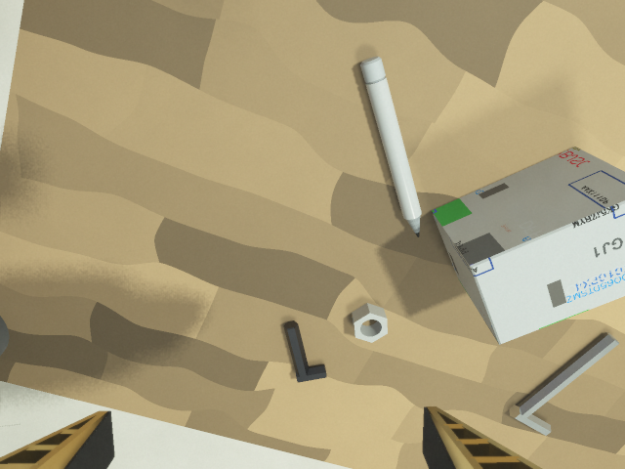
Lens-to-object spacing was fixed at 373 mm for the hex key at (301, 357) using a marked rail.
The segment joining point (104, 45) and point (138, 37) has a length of 20 mm.
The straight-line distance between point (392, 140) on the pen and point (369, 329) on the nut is 158 mm.
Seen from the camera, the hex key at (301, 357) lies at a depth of 373 mm.
